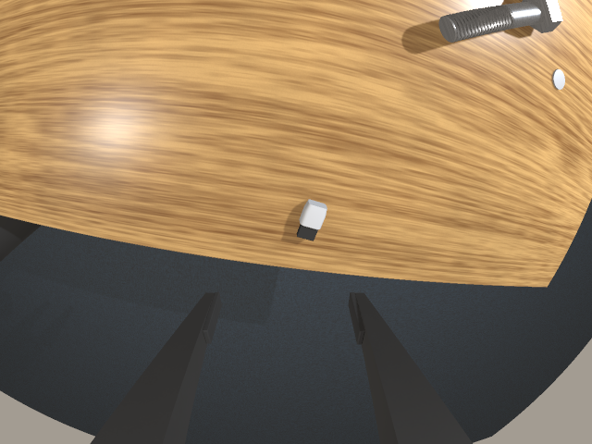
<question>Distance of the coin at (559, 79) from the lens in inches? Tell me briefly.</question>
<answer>I'd estimate 6.6 inches.</answer>
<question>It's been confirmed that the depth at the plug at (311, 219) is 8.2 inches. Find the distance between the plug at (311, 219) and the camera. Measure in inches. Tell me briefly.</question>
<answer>Depth: 8.2 inches.</answer>
